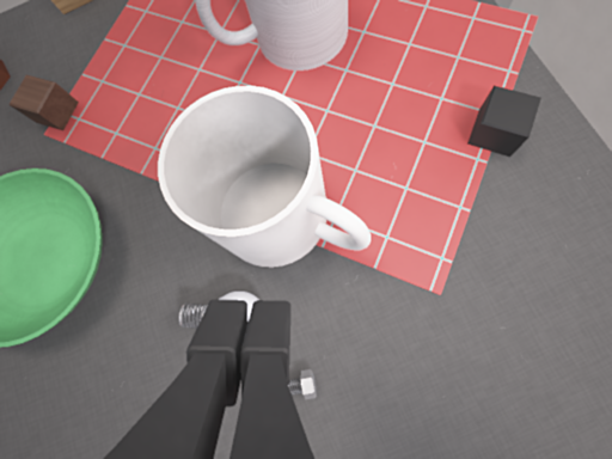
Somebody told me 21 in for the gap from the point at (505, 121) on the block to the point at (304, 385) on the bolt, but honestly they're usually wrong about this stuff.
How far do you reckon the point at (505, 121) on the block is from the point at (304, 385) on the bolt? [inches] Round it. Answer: 9 in
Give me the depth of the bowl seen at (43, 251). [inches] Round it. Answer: 12 in
